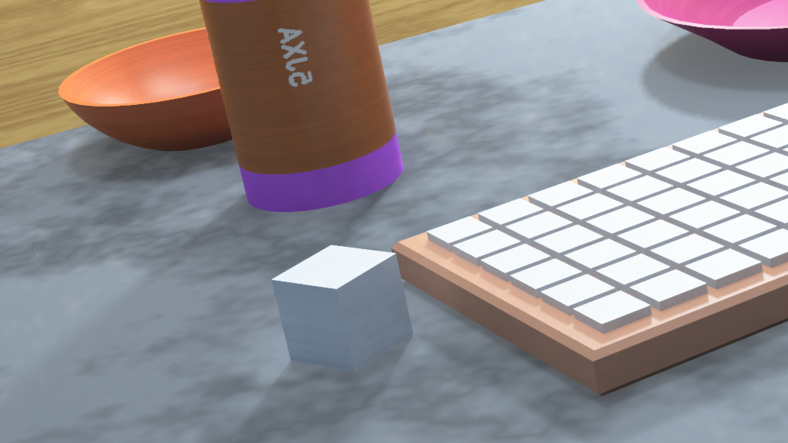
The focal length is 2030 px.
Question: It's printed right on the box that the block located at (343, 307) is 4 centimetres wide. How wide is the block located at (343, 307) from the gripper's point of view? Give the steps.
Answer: Real size ≈ 4.0 cm (given)
So the width is 4.0 cm.
